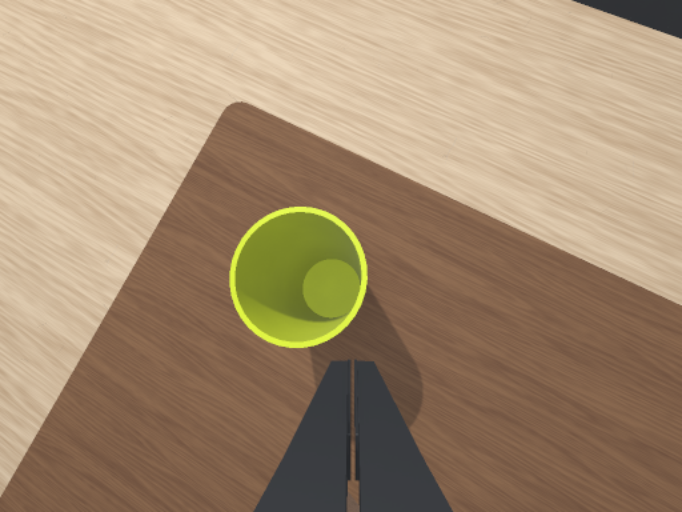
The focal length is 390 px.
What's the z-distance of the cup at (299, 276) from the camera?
30 cm, roughly.
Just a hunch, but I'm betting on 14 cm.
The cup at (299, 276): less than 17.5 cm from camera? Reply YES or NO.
NO
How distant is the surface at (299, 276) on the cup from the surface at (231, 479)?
Looks like 16.5 cm.
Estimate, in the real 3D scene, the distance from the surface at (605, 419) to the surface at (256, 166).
32.5 cm or so.
